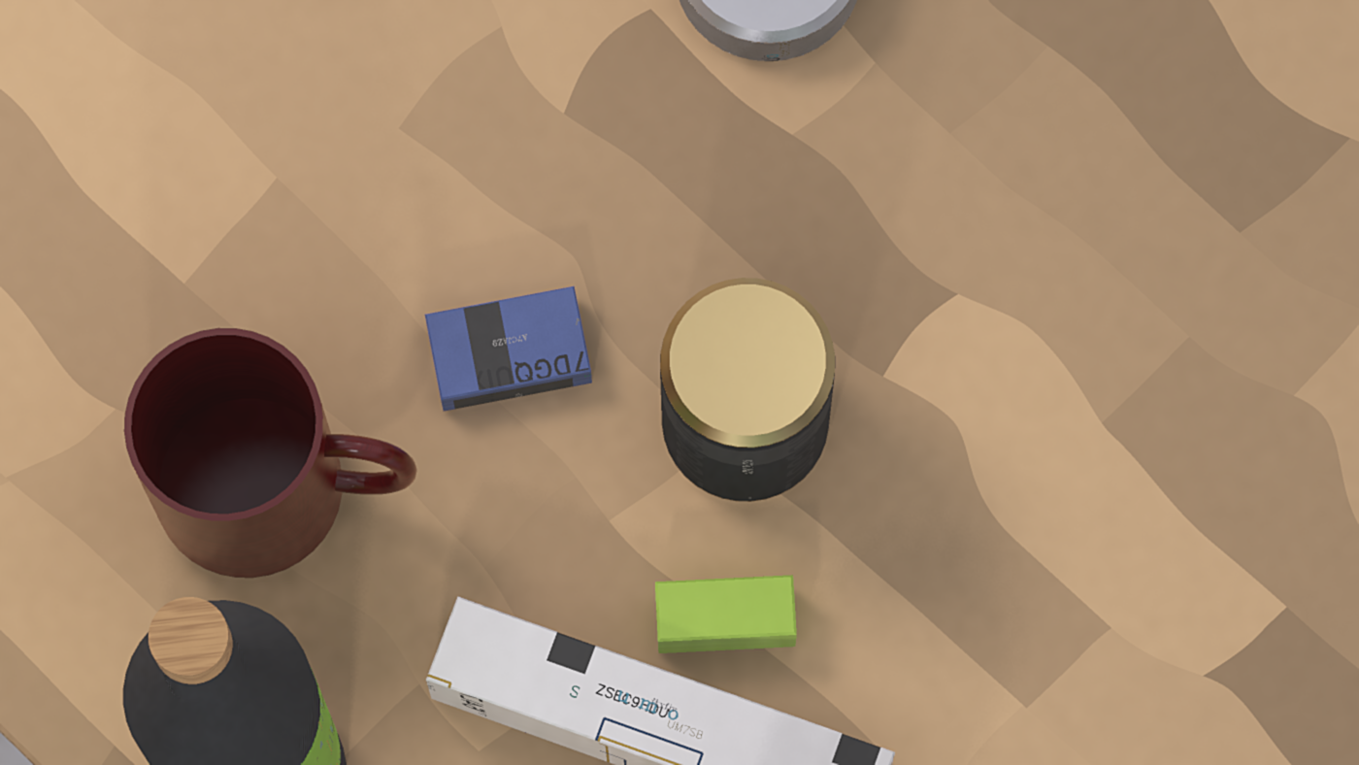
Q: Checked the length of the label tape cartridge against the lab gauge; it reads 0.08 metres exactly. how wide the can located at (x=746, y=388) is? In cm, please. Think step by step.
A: Distance ~ 201.0 cm
Edges: (661, 389), (832, 389)
Span in pixels = 832 - 661 = 171 px
Focal length ~ 4770 px
Actual span = distance * span in pixels / focal length = 201.0 * 171 / 4770 = 7.2 cm
